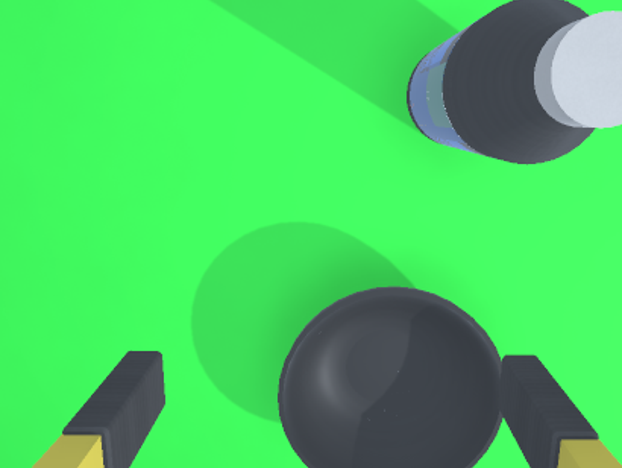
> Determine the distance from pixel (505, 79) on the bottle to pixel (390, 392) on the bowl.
24.3 cm
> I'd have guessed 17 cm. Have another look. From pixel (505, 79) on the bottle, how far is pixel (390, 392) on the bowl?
24.3 cm
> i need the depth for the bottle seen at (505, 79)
17.6 cm
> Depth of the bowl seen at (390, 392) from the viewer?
36.4 cm
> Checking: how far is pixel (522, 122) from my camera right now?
17.8 cm
